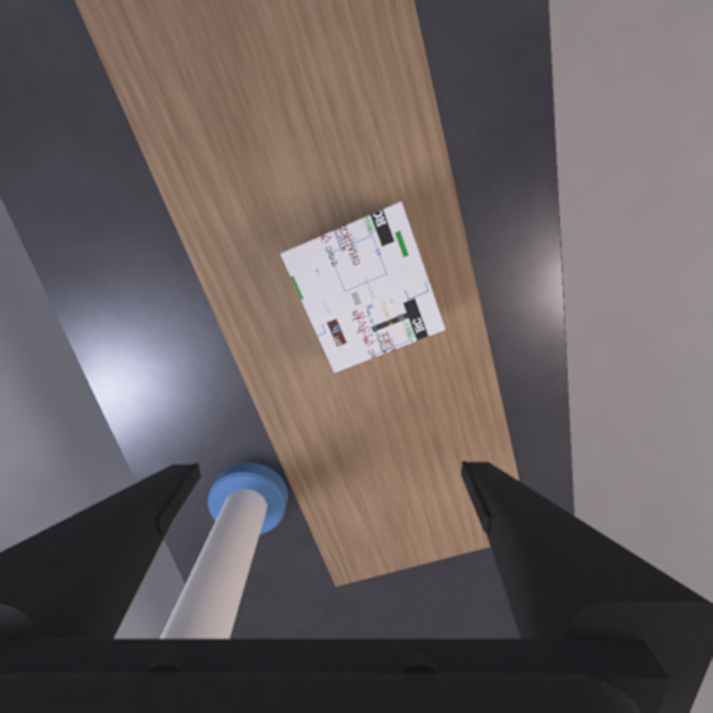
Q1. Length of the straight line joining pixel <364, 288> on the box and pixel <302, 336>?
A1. Between pixel <364, 288> on the box and pixel <302, 336>, the distance is 100 mm.

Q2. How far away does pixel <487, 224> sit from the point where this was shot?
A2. The distance from the camera to pixel <487, 224> is 367 mm.

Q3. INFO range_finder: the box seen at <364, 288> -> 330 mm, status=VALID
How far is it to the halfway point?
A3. It works out to 165 mm.

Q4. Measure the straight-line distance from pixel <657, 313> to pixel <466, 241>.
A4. Measured in 3D, the distance from pixel <657, 313> to pixel <466, 241> is 1262 mm.

